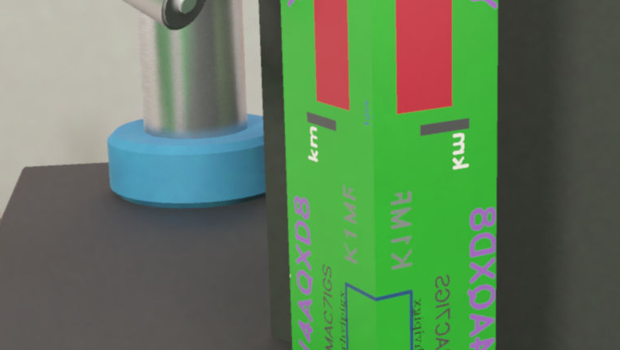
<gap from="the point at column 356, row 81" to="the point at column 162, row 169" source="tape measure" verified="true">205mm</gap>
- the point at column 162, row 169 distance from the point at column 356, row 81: 205mm
